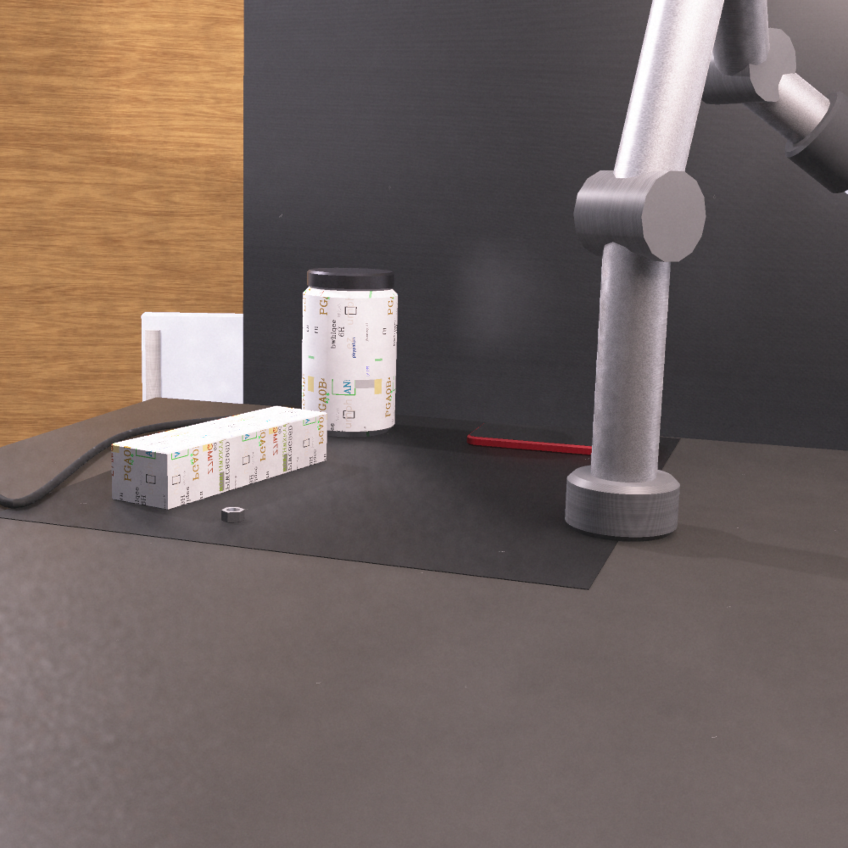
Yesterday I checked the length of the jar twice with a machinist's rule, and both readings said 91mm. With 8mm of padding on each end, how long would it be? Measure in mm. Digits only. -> 107
